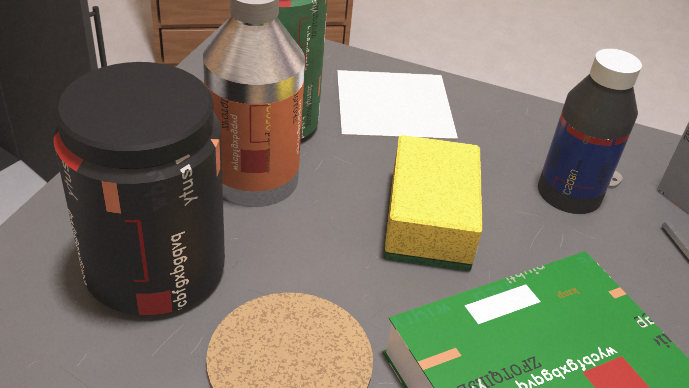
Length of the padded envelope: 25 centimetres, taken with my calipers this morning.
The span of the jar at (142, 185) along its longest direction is 15 centimetres.
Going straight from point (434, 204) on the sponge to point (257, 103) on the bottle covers 13 centimetres.
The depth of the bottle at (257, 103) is 47 centimetres.
